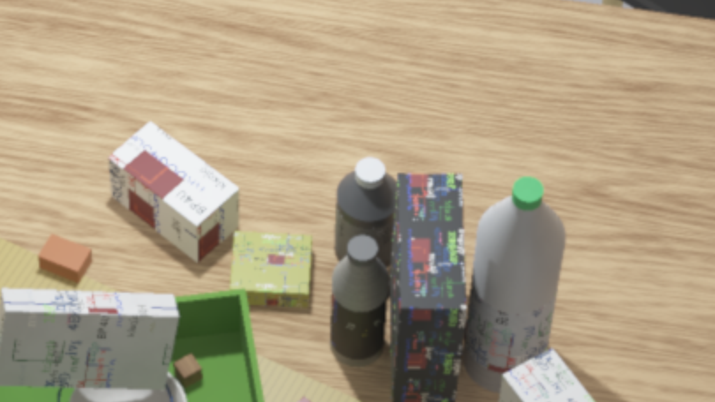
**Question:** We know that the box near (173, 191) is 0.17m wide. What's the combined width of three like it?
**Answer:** 0.51m.

